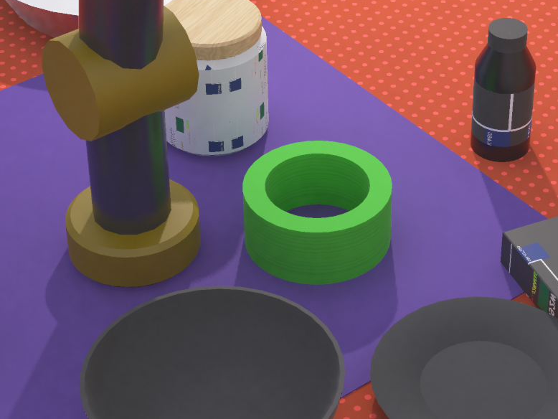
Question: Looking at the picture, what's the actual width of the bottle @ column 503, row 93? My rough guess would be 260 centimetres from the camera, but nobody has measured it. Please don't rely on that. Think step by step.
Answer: Distance from the camera ≈ 133.7 cm
Edges: (473, 87), (534, 92)
Size in the image = √((534 − 473)² + (92 − 87)²) = 61 px
Focal length ≈ 1730 px
Real size = distance from the camera × size in the image / focal length = 133.7 × 61 / 1730 = 4.7 cm
